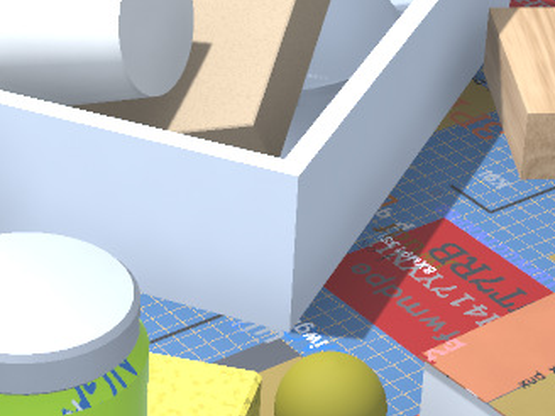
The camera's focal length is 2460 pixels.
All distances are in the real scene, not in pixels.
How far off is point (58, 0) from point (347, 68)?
Approx. 221 mm

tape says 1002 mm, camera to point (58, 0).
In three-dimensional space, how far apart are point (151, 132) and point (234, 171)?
Approx. 40 mm

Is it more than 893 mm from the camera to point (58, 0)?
Yes

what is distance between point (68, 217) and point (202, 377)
Approx. 137 mm

